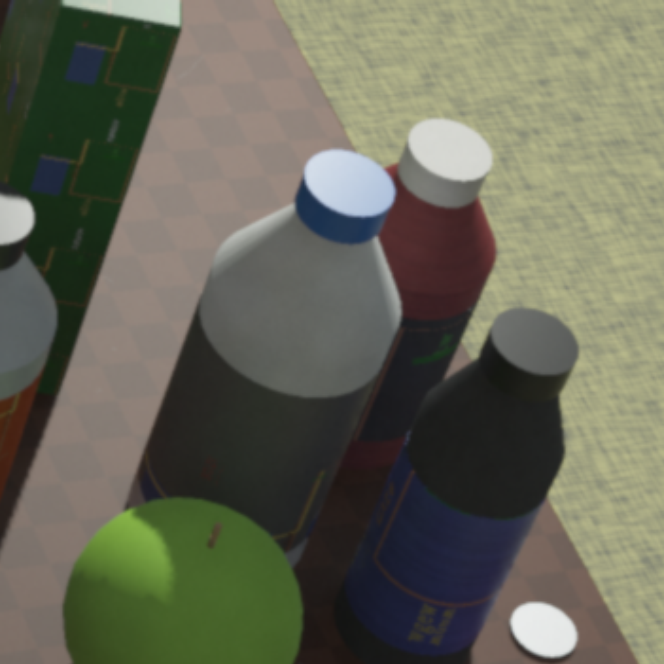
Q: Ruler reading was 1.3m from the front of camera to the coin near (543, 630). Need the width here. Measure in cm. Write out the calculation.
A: Distance from the camera = 130.0 cm (given)
Opposite edges: (514, 616), (573, 646)
Size in the image = √((573 - 514)² + (646 - 616)²) = 66 px
Focal length ≈ 3680 px
Real size = distance from the camera · size in the image / focal length = 130.0 · 66 / 3680 = 2.3 cm
